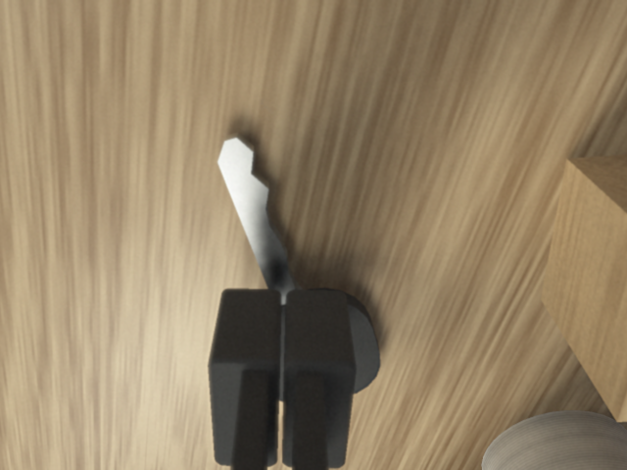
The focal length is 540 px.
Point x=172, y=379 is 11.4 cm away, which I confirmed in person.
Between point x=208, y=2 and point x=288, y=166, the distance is 2.8 cm.
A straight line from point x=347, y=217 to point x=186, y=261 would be 3.1 cm long.
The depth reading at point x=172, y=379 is 11.4 cm.
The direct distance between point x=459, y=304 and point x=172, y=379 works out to 6.2 cm.
